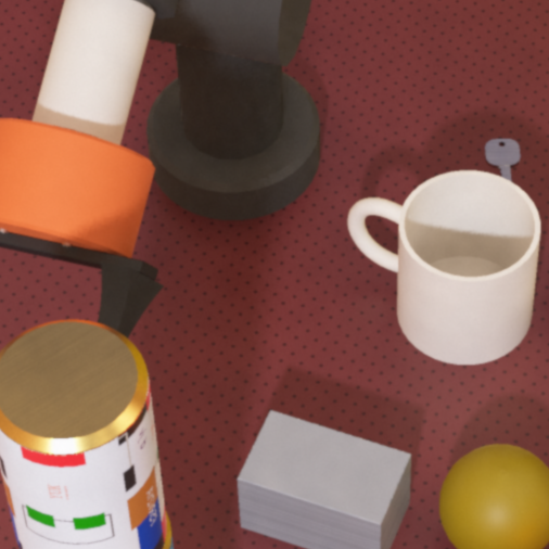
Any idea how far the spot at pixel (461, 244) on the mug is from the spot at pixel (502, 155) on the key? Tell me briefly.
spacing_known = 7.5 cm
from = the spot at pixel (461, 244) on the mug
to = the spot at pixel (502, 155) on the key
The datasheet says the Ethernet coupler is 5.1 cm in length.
It comes to 7.5 cm.
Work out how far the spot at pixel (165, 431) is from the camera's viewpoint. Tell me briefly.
The depth is 119.7 cm.
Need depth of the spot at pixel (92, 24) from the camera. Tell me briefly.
Depth: 98.3 cm.
